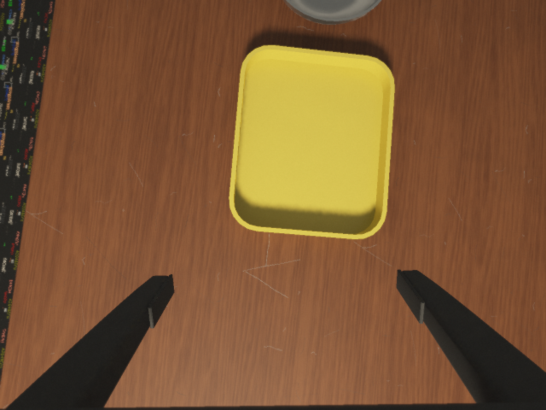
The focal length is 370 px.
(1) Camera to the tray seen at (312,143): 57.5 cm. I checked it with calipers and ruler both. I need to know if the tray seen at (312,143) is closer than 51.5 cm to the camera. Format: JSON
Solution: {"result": false}
